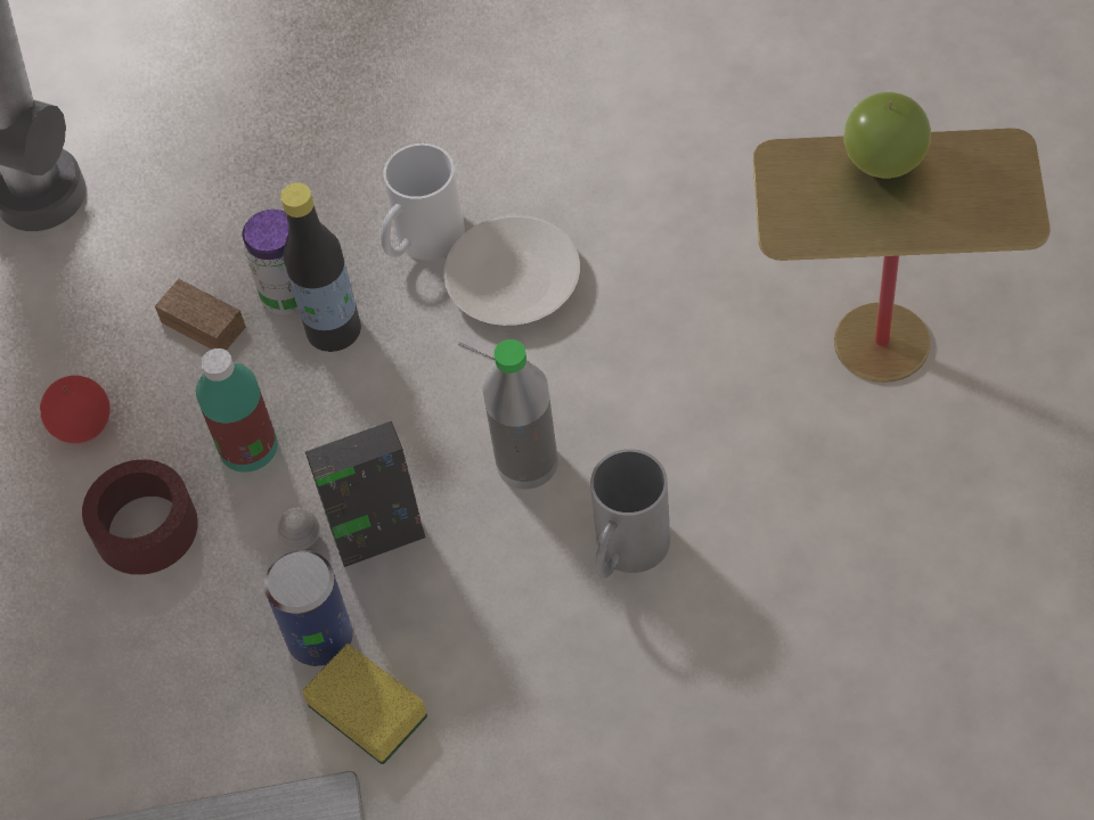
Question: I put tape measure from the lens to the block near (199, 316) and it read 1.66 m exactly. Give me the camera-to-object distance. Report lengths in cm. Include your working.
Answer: Distance = 166.0 cm (given)
There's nothing to calculate: the depth is 166.0 cm.
